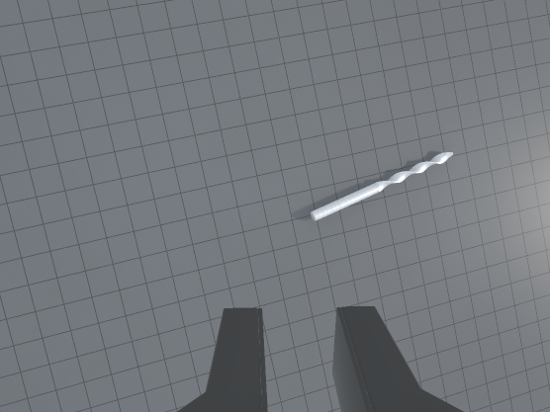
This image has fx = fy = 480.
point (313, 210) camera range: 7 in
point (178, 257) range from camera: 6.6 in
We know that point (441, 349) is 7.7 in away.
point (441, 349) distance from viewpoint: 7.7 in
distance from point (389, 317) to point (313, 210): 2.1 in
